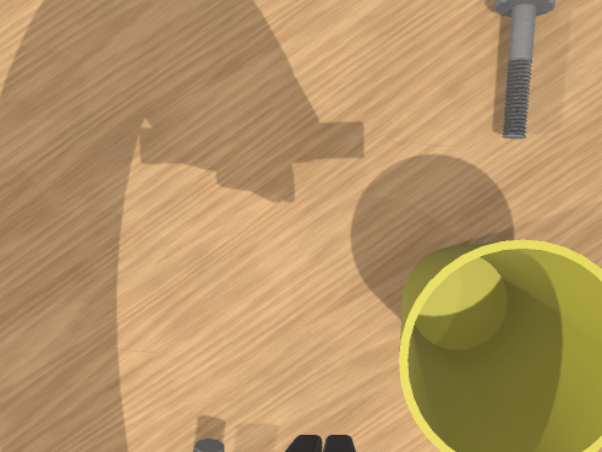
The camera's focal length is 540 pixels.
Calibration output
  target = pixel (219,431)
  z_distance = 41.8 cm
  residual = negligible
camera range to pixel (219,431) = 41.8 cm
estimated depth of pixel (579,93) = 38 cm
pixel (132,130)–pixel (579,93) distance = 33.2 cm
